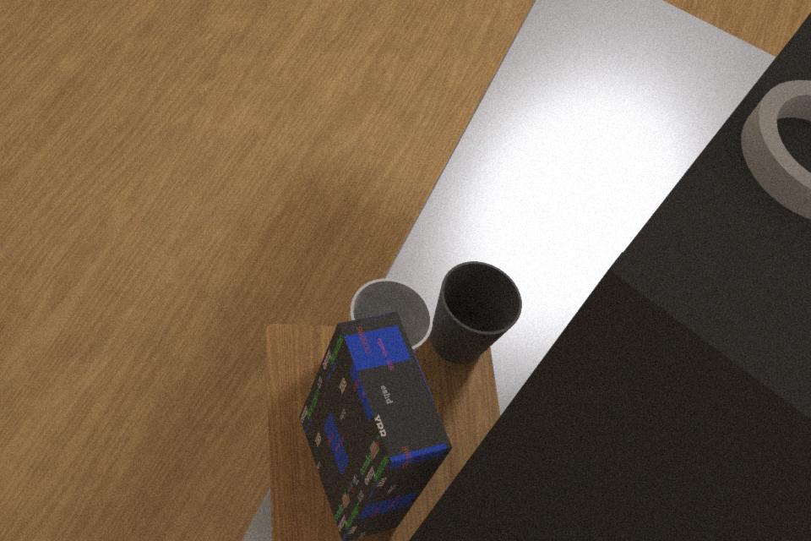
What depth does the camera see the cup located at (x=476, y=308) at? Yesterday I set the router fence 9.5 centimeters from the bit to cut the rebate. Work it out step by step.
Physical size ≈ 11.4 cm
Opposite edges: (431, 343), (506, 275)
Size in the image = √((506 - 431)² + (343 - 275)²) = 101 px
Focal length ≈ 1180 px
Depth = focal length · physical size / size in the image = 1180 · 11.4 / 101 = 133.2 cm
